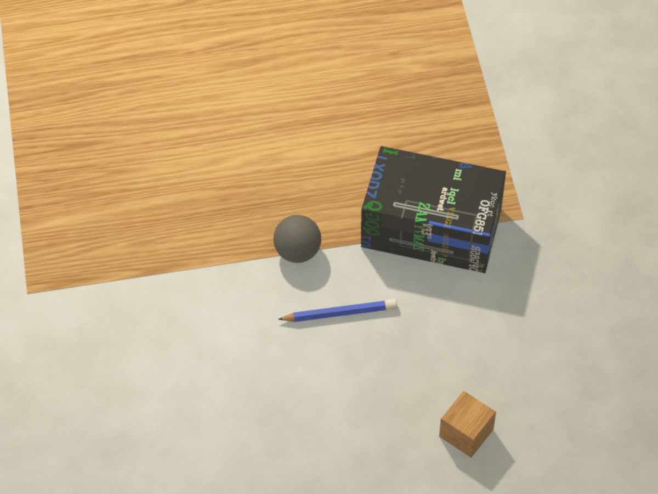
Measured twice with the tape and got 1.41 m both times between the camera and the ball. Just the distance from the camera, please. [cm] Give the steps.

Distance = 141.0 cm (as stated)
So the depth is 141.0 cm.
